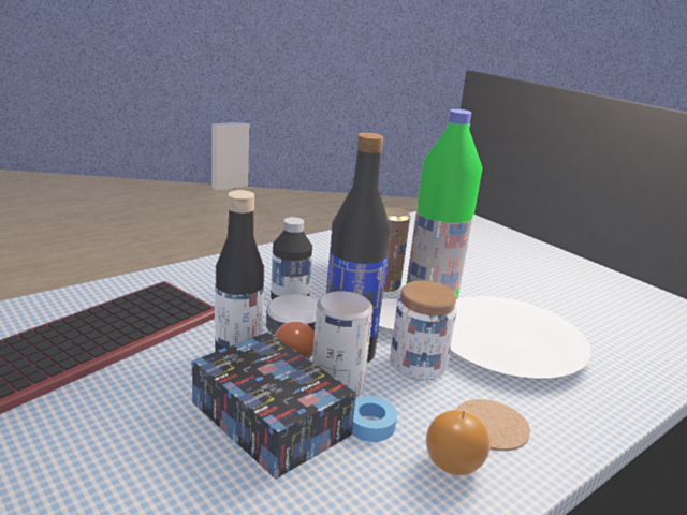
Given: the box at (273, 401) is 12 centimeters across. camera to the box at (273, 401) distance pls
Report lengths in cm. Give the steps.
Physical size ≈ 12.0 cm (your figure)
Opposite edges: (233, 440), (307, 359)
Size in the image = √((307 - 233)² + (440 - 359)²) = 110 px
Focal length ≈ 620 px
Distance = focal length × physical size / size in the image = 620 × 12.0 / 110 = 67.6 cm
